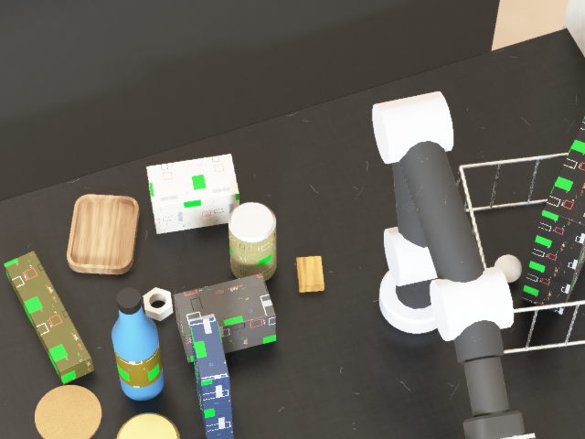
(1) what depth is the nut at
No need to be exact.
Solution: Approx. 2.3 meters.
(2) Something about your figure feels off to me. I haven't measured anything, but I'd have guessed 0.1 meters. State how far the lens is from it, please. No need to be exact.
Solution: Approx. 2.3 meters.
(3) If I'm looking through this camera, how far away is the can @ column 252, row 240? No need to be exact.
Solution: Approx. 2.2 meters.
